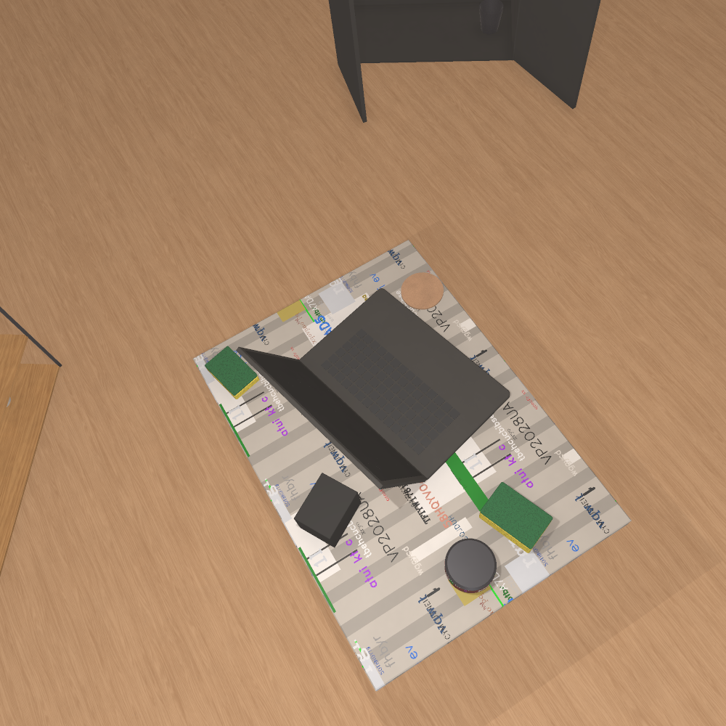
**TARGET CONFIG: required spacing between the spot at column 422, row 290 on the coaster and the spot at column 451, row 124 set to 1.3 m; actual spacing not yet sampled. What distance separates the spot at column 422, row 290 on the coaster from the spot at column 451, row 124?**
1.22 m

